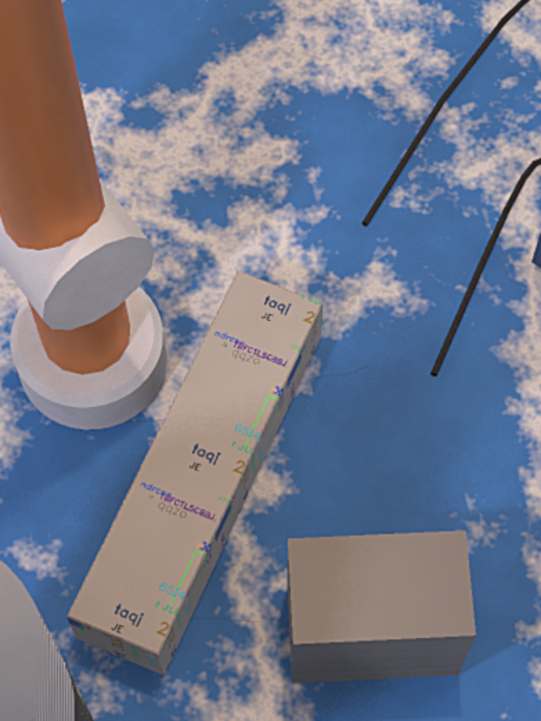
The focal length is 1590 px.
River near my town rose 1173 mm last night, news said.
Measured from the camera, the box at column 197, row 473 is 733 mm away.
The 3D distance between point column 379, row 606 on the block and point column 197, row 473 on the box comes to 113 mm.
